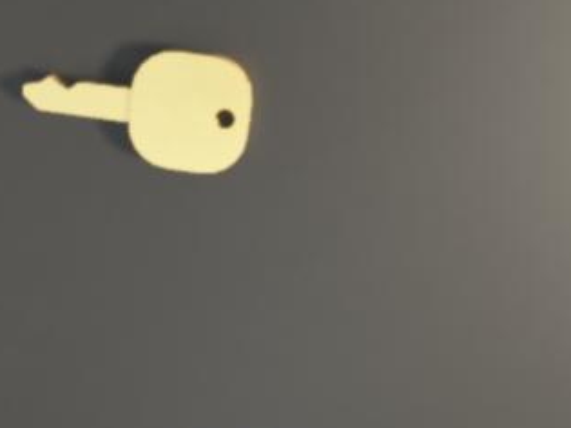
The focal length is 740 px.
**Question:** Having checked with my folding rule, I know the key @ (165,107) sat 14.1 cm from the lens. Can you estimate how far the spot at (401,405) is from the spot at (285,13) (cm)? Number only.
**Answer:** 9.1

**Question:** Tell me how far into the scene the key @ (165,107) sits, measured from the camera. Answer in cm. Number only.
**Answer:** 14.1

